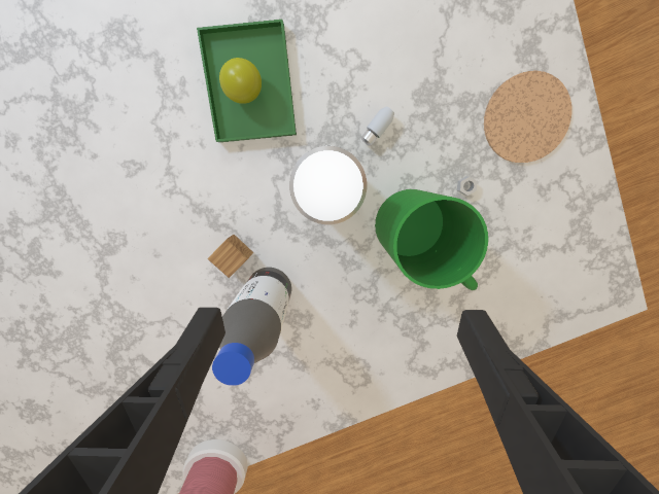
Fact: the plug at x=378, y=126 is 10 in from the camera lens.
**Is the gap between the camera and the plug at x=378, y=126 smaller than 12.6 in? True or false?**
true

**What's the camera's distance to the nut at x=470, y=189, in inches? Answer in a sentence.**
The camera sees the nut at x=470, y=189 at a depth of 10.9 in.

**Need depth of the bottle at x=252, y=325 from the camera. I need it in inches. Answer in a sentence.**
The bottle at x=252, y=325 sits 7.9 in from the camera.

